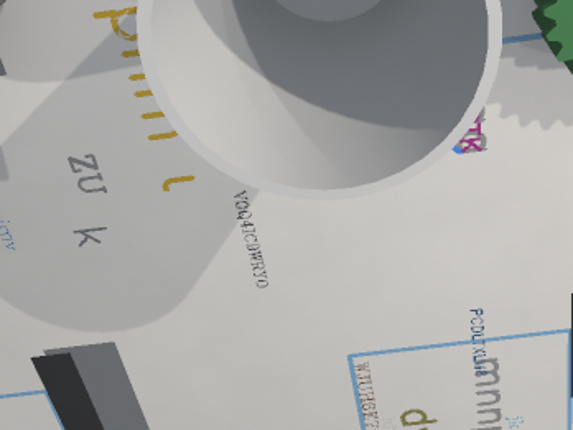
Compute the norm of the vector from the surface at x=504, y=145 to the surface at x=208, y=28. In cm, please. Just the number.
12.8
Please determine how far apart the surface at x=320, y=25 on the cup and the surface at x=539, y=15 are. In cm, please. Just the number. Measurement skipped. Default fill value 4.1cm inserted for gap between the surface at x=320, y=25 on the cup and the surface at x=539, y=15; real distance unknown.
7.2
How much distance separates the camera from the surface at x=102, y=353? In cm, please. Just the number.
34.2
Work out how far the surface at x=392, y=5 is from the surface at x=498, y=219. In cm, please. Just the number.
10.2
